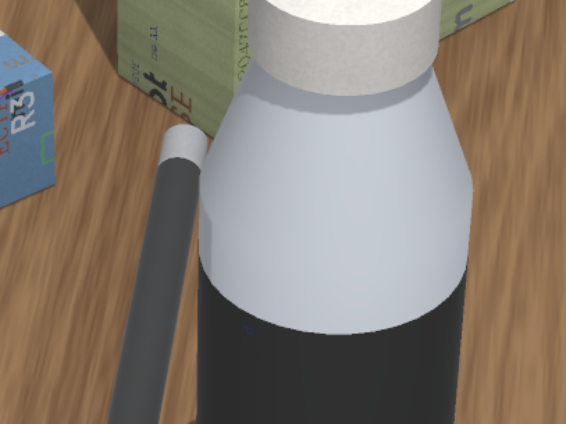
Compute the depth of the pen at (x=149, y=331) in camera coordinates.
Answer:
Its depth is about 594 mm.
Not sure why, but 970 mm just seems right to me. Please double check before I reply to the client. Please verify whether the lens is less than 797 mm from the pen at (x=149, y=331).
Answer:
yes
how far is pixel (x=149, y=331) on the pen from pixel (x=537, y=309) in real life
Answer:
Around 82 mm, point to point.
